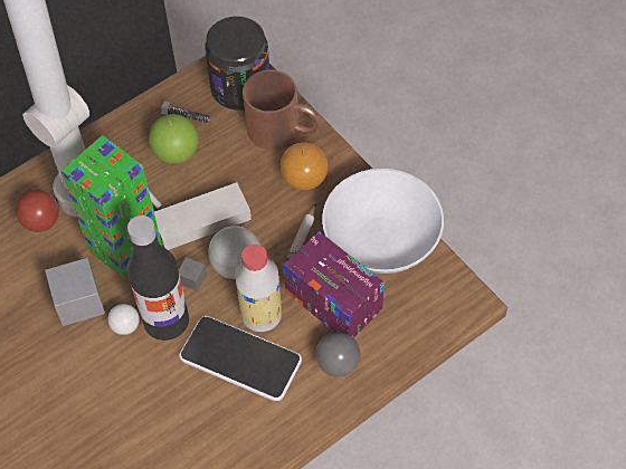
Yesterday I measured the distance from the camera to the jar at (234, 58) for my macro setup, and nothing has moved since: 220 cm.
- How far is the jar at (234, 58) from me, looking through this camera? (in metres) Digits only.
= 2.2
